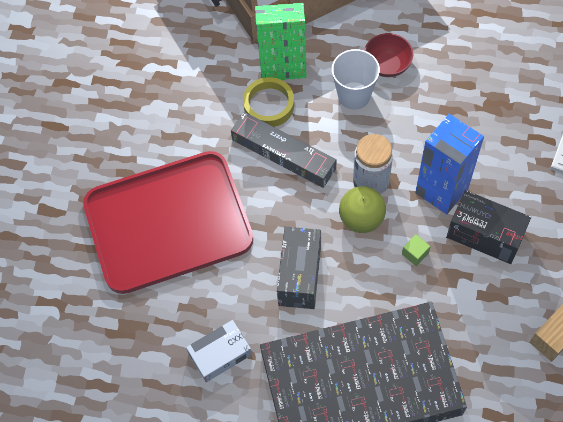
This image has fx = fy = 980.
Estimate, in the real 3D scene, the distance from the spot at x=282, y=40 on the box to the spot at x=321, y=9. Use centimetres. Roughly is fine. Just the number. 20
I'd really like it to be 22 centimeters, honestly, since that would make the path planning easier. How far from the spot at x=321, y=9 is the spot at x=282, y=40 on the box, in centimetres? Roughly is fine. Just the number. 20
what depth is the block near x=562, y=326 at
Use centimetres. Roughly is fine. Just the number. 161
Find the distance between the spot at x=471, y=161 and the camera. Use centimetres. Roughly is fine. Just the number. 164
